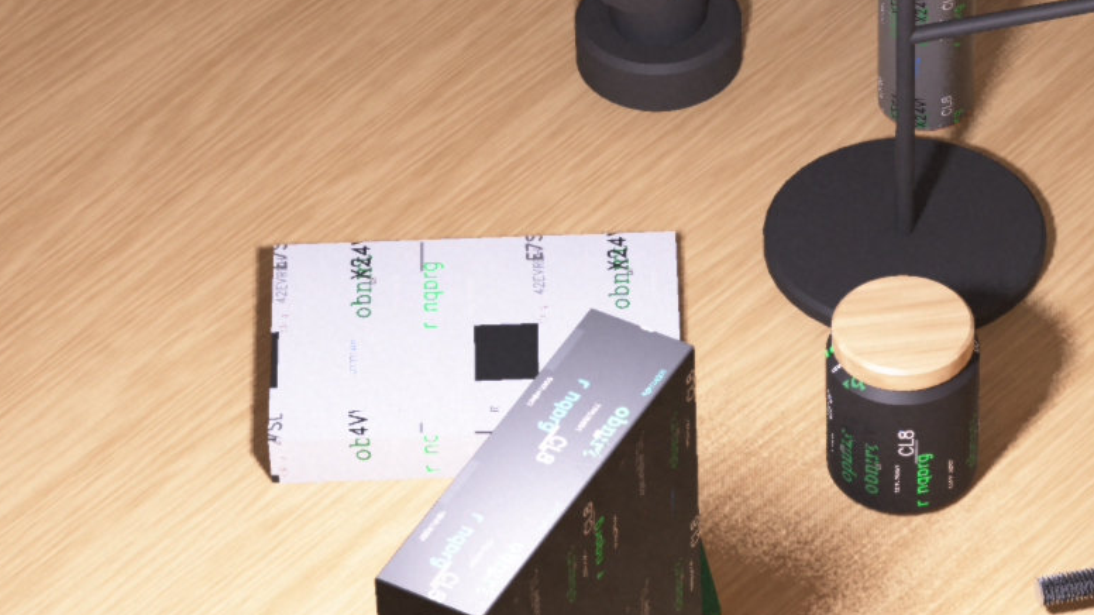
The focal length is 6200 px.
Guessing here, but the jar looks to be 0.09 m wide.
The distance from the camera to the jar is 3.13 m.
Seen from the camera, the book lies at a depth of 3.25 m.
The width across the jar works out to 0.08 m.
